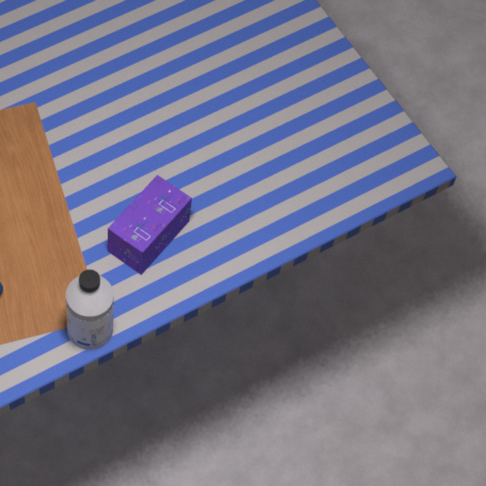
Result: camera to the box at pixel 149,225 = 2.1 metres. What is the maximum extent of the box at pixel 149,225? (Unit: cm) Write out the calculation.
Distance = 210.0 cm, as given
Edge pixels: (118, 258), (179, 190)
Span in the image = sqrt((179 - 118)**2 + (258 - 190)**2) = 91 px
Focal length ~ 1390 px
Actual span = distance * span in the image / focal length = 210.0 * 91 / 1390 = 13.7 cm
